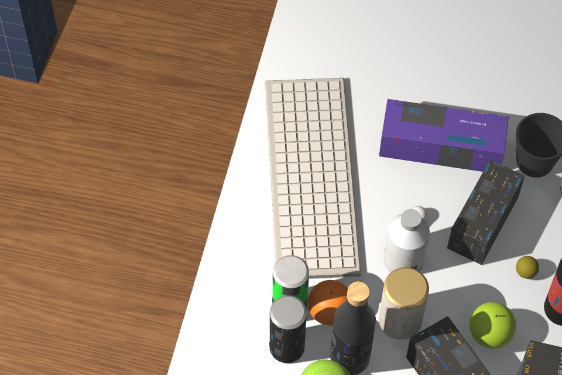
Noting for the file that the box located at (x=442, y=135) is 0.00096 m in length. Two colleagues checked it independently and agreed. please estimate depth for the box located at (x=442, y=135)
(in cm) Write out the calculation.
0.00096 m can't be right, so I'll go by the picture.
Real size ≈ 19.4 cm
Edges: (382, 127), (505, 145)
Apparent size = √((505 - 382)² + (145 - 127)²) = 124 px
Focal length ≈ 1560 px
Distance from the camera = focal length · real size / apparent size = 1560 · 19.4 / 124 = 244.1 cm
